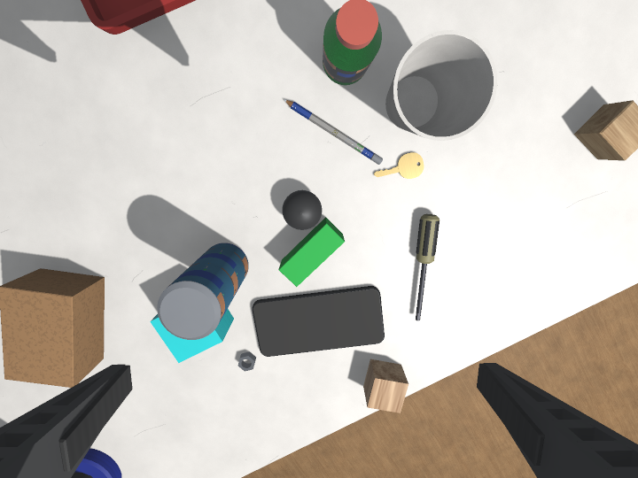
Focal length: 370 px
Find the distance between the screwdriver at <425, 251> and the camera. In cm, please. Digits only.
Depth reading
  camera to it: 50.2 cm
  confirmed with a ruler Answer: 50.2
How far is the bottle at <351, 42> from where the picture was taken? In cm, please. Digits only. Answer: 32.8
